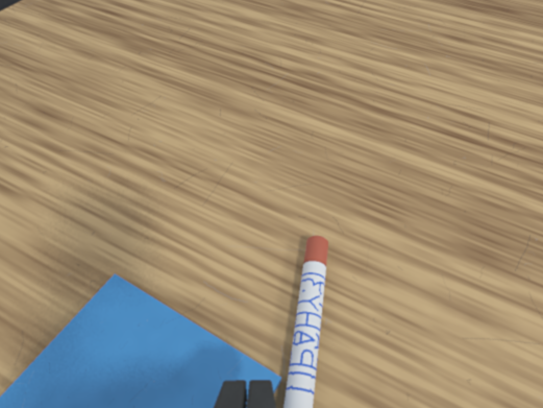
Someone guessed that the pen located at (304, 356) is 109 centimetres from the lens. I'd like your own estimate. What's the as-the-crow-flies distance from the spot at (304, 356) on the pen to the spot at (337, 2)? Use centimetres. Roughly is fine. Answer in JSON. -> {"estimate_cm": 30}
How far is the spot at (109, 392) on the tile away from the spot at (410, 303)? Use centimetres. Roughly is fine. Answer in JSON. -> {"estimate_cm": 13}
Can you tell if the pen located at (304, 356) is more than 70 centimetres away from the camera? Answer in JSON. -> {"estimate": false}
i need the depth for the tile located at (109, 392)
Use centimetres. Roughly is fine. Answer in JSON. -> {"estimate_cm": 13}
